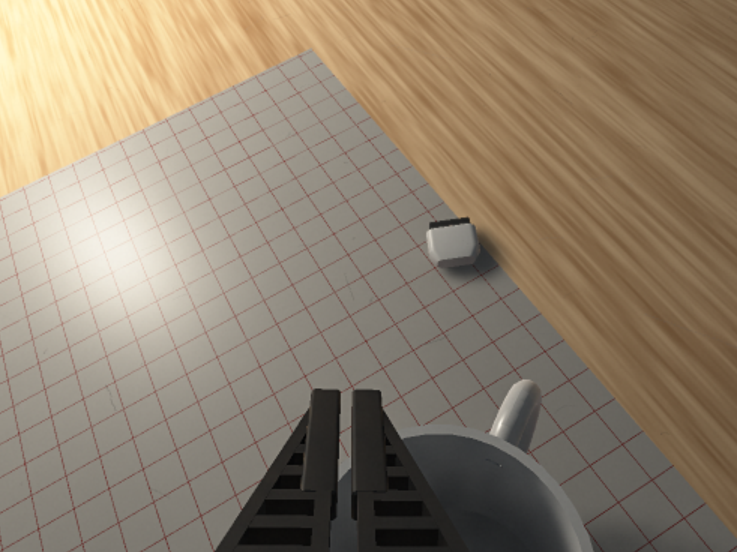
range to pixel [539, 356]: 12.4 in.
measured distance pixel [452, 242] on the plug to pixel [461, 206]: 1.4 in.
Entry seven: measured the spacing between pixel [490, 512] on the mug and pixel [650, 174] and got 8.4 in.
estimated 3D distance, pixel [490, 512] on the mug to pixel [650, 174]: 8.4 in.
